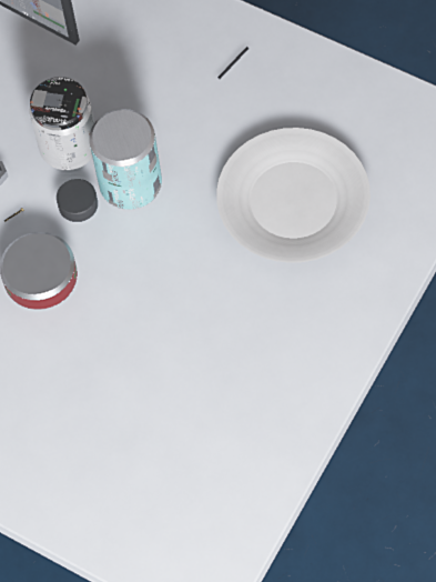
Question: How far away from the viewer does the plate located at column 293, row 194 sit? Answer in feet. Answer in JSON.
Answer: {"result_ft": 7.2}

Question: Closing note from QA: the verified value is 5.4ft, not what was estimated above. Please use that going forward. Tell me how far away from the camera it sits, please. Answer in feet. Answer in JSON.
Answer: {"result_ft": 5.4}

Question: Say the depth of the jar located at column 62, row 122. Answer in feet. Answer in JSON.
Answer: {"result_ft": 5.3}

